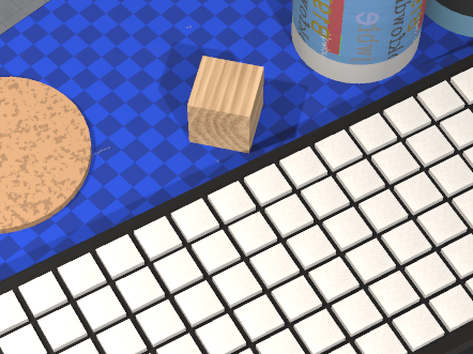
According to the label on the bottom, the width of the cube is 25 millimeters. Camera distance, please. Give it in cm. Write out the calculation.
Real span = 2.5 cm (given)
Edges: (190, 97), (260, 110)
Apparent span = √((260 - 190)² + (110 - 97)²) = 71 px
Focal length ≈ 1360 px
Distance = focal length · real span / apparent span = 1360 · 2.5 / 71 = 47.9 cm
